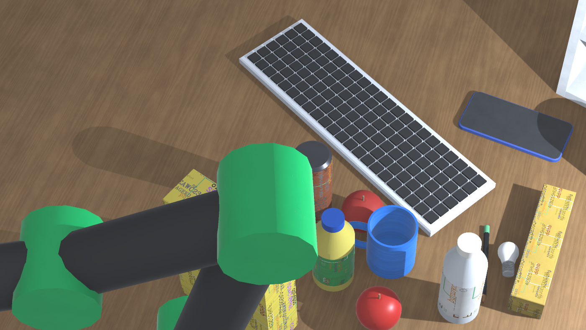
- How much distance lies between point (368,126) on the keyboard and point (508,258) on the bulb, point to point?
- 0.3 m
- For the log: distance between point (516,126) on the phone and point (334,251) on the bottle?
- 0.4 m
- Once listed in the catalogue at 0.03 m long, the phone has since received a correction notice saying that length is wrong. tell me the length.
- 0.16 m
